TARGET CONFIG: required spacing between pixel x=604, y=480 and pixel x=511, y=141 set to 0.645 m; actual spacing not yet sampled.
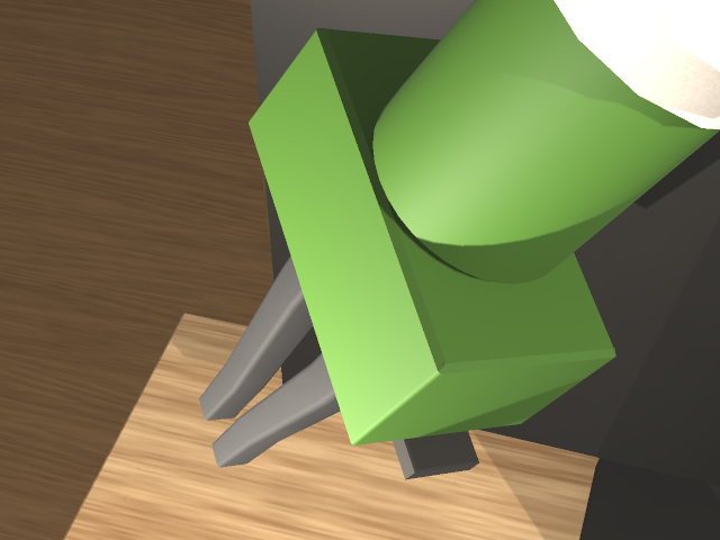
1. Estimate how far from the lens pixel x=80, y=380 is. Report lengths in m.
1.923
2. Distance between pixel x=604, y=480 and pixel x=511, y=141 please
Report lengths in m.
0.572
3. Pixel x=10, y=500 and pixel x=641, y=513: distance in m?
1.184
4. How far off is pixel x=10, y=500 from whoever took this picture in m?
1.772
